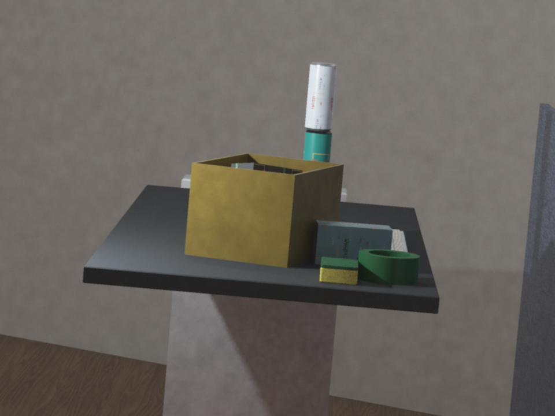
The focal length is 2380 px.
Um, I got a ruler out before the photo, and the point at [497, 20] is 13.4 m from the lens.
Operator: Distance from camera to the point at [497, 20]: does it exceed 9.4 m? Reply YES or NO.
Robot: YES
